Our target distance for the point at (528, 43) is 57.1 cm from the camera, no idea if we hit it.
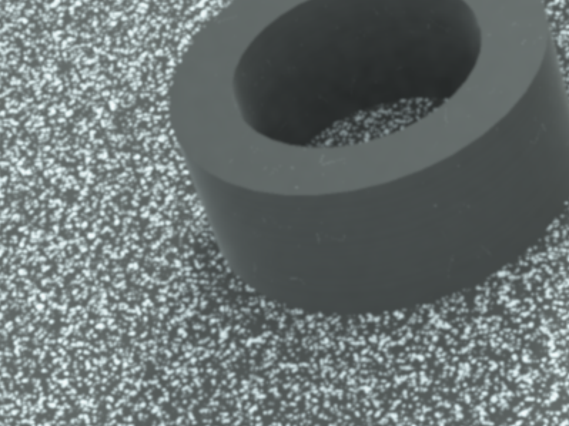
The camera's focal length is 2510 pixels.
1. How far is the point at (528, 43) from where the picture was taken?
approximately 72.2 cm
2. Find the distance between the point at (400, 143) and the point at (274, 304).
approximately 6.9 cm
